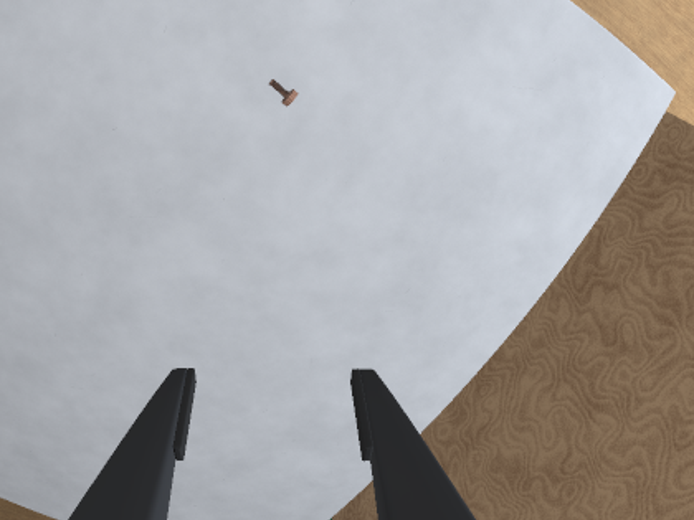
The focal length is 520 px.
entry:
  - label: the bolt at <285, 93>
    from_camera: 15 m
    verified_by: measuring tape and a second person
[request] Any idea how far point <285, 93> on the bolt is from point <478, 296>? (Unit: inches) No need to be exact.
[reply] 11 inches.
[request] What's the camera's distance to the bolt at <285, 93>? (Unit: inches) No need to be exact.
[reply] I think there's been a mix-up: it looks like 15 inches, not 15 m.
